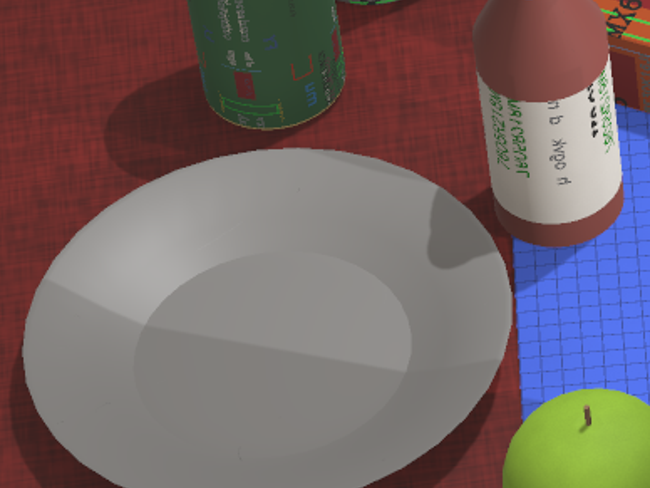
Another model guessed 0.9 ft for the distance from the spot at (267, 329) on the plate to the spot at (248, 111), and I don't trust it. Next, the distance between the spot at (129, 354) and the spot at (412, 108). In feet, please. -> The segment joining the spot at (129, 354) and the spot at (412, 108) has a length of 0.6 ft.
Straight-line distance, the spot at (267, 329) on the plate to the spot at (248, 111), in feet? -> In the real scene, the spot at (267, 329) on the plate and the spot at (248, 111) are separated by 0.4 ft, point to point.
